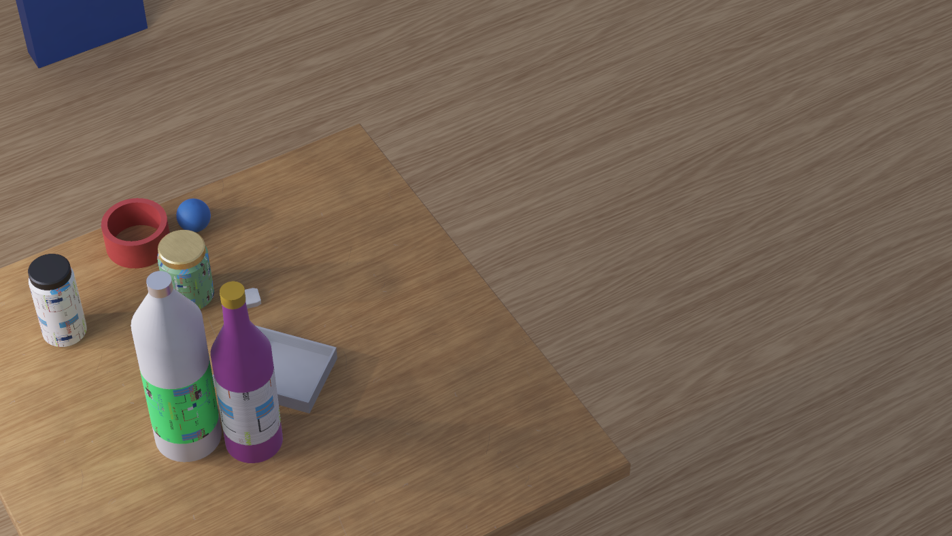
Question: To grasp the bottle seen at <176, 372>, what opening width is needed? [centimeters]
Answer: 9

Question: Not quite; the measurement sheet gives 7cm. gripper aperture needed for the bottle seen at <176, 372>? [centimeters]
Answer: 7

